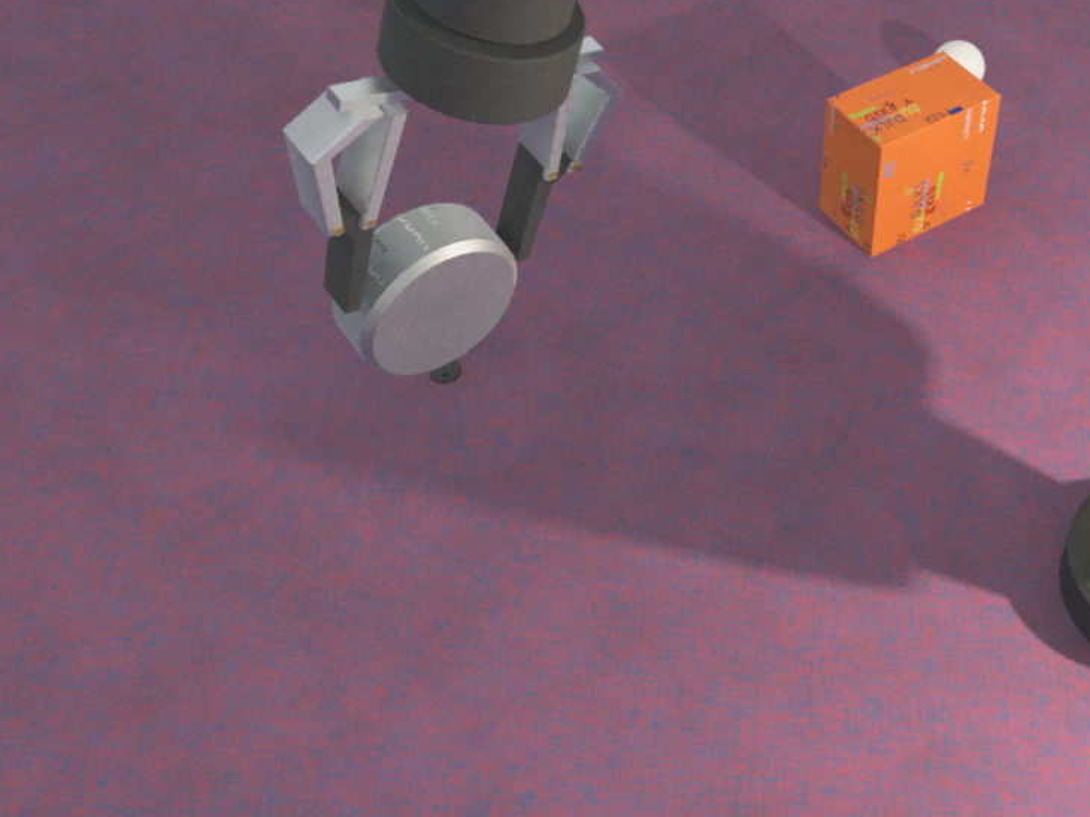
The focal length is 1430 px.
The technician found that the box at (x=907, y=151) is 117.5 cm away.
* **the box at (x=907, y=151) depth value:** 117.5 cm
